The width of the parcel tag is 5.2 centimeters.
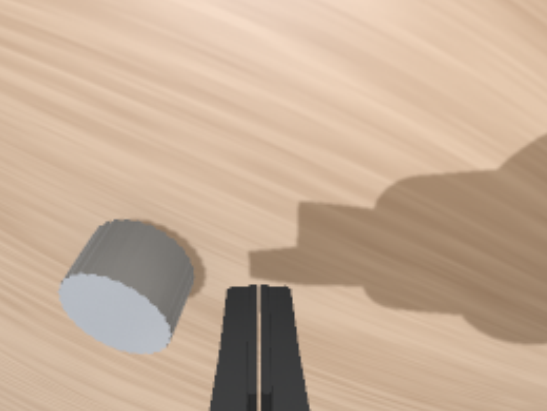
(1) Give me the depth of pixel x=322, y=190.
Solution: around 9.4 centimeters
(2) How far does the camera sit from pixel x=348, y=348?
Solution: around 12.5 centimeters
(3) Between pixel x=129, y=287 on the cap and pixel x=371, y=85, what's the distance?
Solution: around 6.4 centimeters
